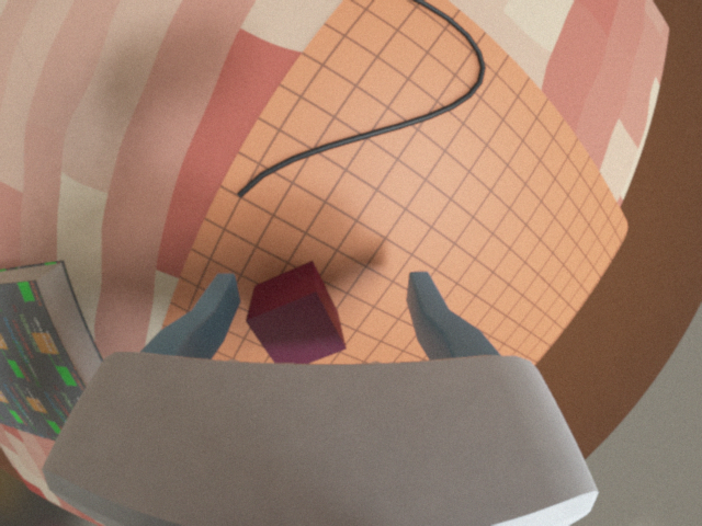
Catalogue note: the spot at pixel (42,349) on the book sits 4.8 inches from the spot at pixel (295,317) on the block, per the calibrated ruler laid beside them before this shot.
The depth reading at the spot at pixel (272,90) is 3.5 inches.
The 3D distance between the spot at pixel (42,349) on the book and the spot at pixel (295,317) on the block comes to 4.8 inches.
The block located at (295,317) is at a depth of 3.7 inches.
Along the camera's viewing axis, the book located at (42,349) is 3.4 inches out.
